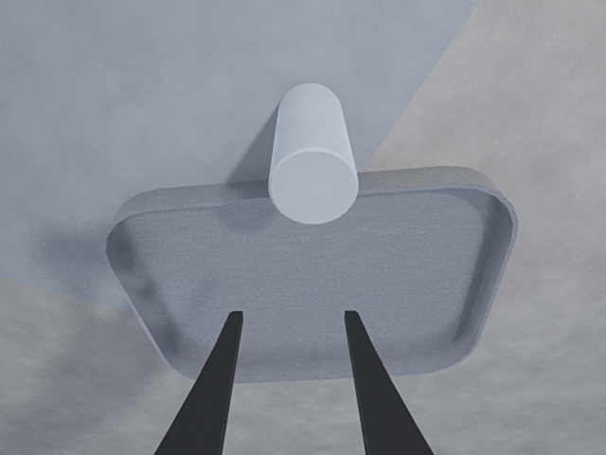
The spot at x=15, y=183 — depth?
The camera is 10.4 inches from the spot at x=15, y=183.

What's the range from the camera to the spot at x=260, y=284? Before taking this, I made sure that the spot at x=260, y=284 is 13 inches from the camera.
According to the information above, 13 inches.

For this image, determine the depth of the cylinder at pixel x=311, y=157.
It's 6.1 inches away.

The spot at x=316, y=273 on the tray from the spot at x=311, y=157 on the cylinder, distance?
7.1 inches

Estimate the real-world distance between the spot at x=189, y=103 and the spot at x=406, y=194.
6.4 inches

